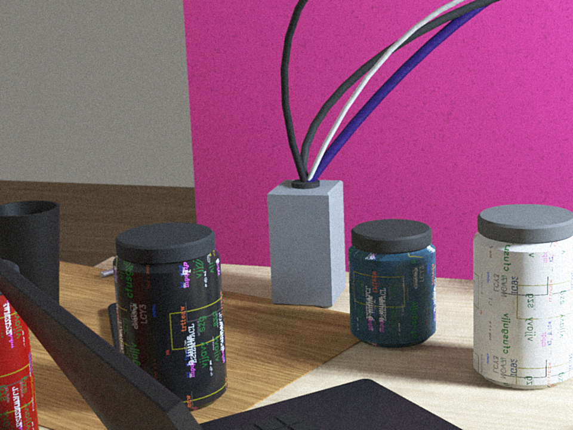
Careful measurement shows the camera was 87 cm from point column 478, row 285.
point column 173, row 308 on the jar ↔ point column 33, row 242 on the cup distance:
30.2 cm
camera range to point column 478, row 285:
87 cm
